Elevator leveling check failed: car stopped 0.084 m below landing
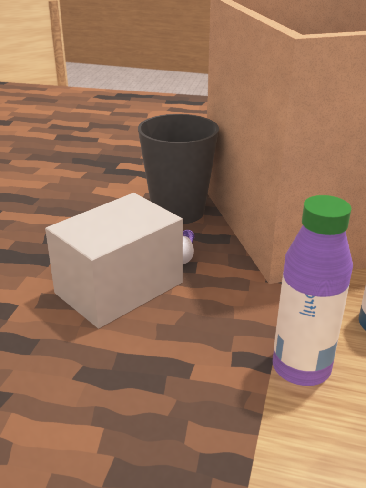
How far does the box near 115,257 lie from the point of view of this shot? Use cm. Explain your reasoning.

Actual size ≈ 12.3 cm
Edge pixels: (53, 285), (182, 234)
Size in the image = √((182 − 53)² + (285 − 234)²) = 139 px
Focal length ≈ 560 px
Depth = focal length × actual size ÷ size in the image = 560 × 12.3 ÷ 139 = 49.6 cm
